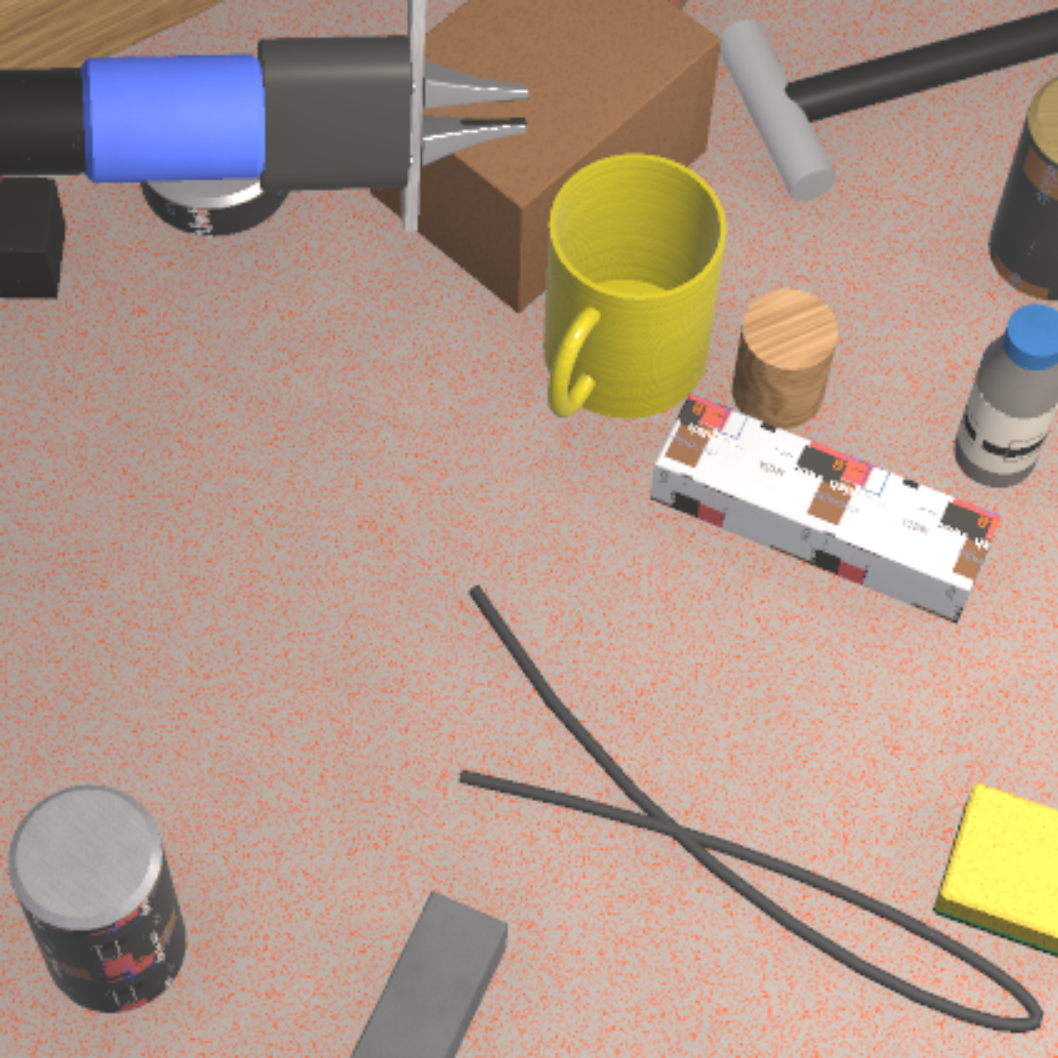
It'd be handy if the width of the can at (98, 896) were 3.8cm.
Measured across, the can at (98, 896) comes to 6.3cm.
